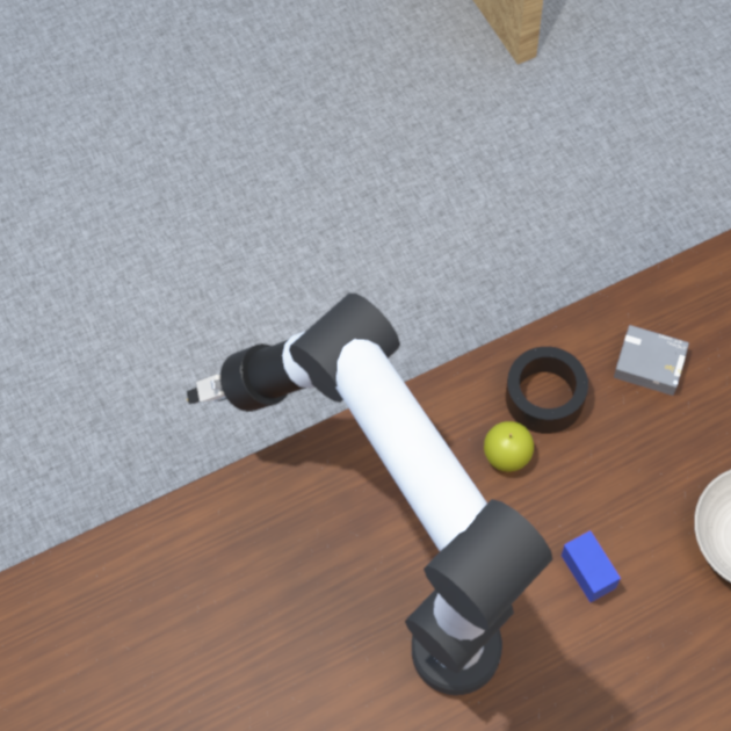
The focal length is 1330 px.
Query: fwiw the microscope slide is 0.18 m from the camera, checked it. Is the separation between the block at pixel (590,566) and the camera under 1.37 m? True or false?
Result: false
